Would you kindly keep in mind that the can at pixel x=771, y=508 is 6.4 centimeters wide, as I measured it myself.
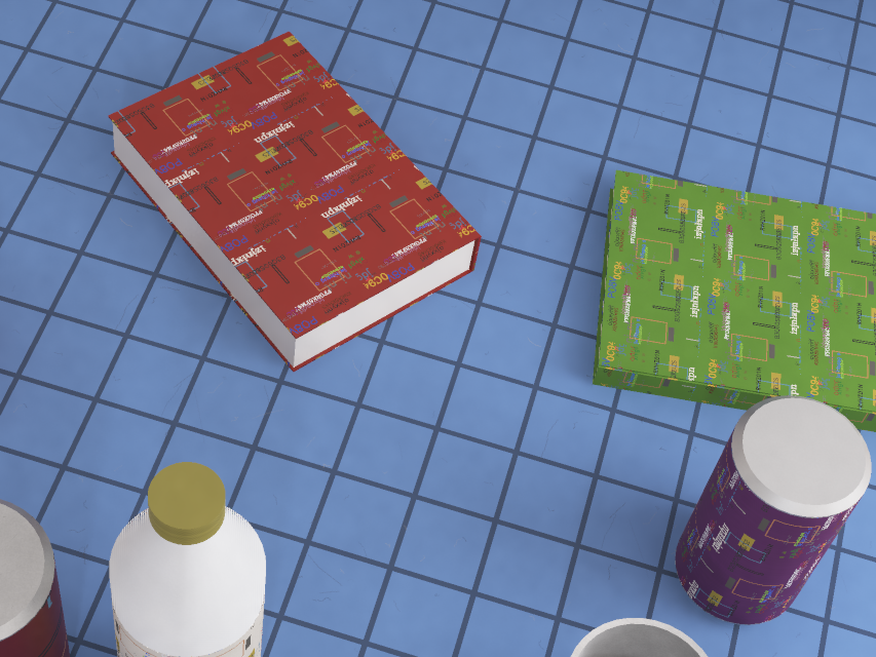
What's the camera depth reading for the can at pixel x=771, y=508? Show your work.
True size ≈ 6.4 cm, as given
Edge pixels: (708, 479), (832, 541)
Size in the image = √((832 − 708)² + (541 − 479)²) = 139 px
Focal length ≈ 1700 px
Depth = focal length × true size ÷ size in the image = 1700 × 6.4 ÷ 139 = 78.3 cm
